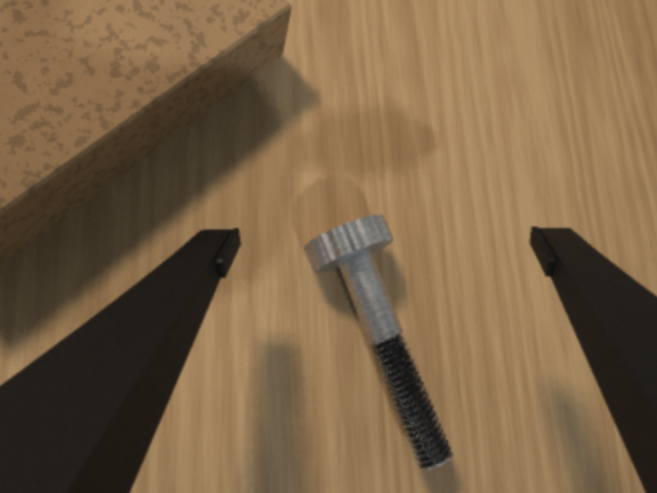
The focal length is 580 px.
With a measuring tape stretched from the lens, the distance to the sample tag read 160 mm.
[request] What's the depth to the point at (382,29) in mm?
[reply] approx. 194 mm
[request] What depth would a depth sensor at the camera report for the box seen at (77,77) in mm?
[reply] approx. 144 mm
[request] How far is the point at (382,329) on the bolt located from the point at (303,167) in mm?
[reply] approx. 56 mm
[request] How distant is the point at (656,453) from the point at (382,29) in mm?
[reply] approx. 159 mm
